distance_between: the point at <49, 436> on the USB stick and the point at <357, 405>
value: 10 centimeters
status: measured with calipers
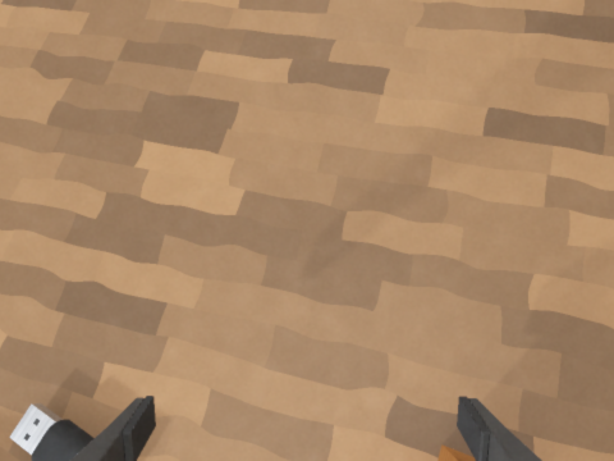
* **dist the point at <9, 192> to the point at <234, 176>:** 9.9 centimeters
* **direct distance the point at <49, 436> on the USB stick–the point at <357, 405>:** 10 centimeters
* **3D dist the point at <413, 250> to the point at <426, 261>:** 0.6 centimeters
